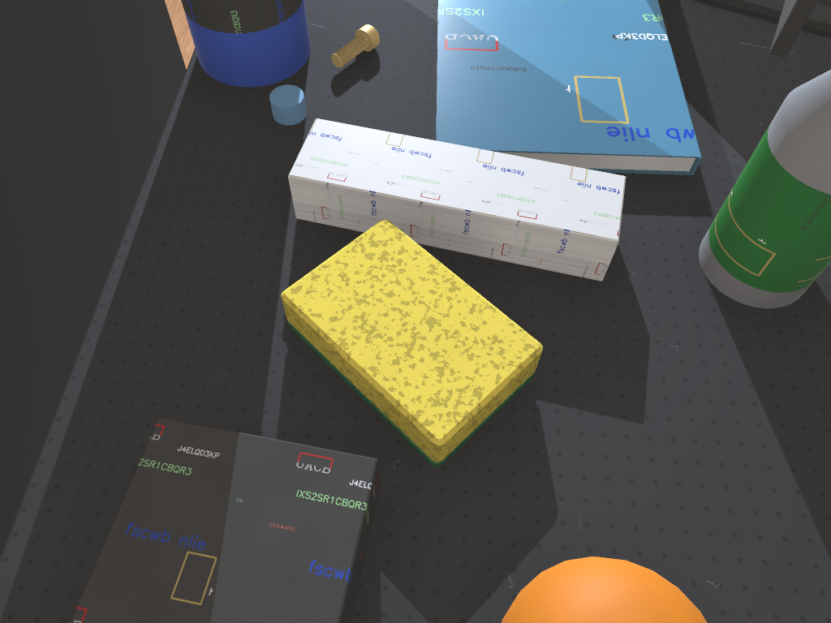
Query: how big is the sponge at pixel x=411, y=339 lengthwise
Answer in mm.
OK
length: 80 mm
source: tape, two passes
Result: 80
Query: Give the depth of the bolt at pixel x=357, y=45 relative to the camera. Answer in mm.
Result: 335
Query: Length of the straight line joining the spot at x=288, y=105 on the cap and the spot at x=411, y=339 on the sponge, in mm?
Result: 140
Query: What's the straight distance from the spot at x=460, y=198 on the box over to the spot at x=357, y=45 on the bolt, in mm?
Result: 125
